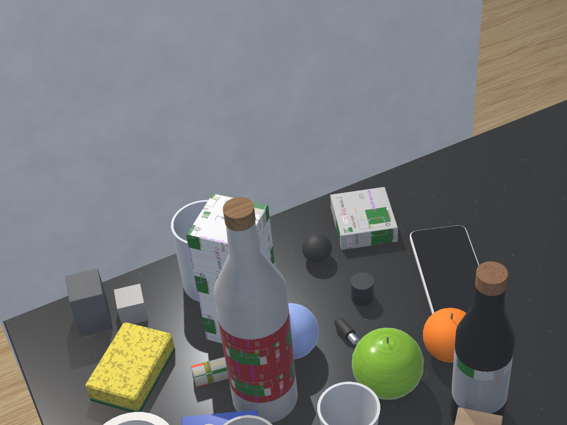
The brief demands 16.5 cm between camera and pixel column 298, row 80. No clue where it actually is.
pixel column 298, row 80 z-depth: 161.3 cm
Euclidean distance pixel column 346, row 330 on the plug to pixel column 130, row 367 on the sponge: 26 cm
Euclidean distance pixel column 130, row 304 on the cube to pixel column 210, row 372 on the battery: 14.5 cm
